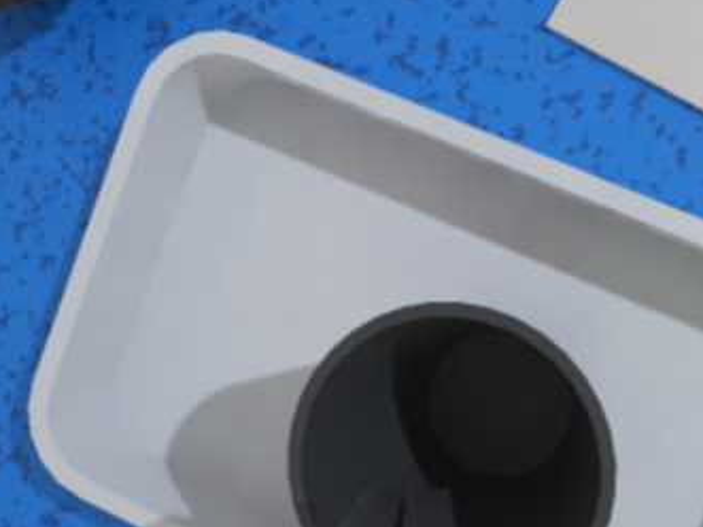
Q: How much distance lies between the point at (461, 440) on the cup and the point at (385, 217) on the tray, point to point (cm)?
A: 7 cm
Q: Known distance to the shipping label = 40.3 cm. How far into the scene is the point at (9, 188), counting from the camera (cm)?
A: 29.6 cm
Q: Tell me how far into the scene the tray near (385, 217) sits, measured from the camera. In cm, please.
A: 25.3 cm
